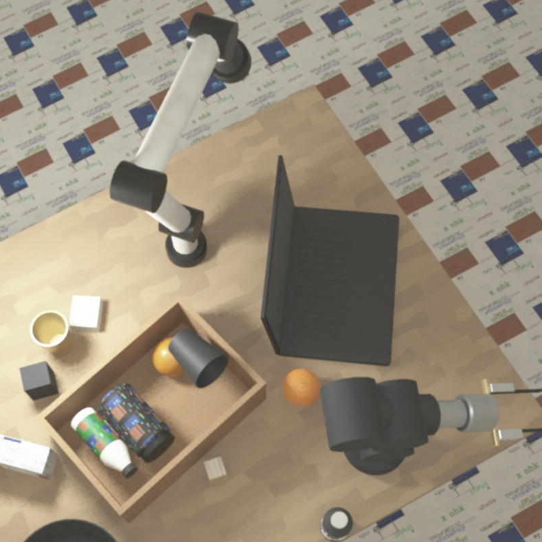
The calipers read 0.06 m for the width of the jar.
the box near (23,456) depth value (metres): 1.27
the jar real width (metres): 0.06
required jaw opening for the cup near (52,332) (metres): 0.08
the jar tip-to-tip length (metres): 0.12
